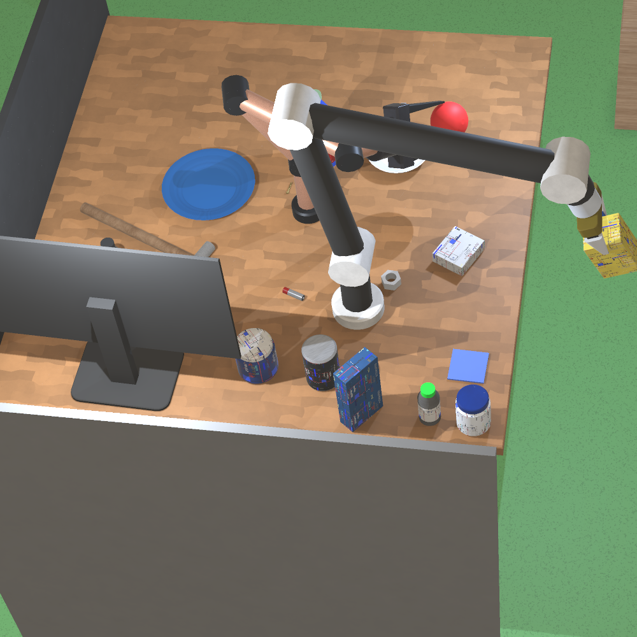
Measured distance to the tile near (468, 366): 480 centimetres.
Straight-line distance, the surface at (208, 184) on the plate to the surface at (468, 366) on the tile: 104 centimetres.
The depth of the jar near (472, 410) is 457 centimetres.
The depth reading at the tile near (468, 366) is 480 centimetres.
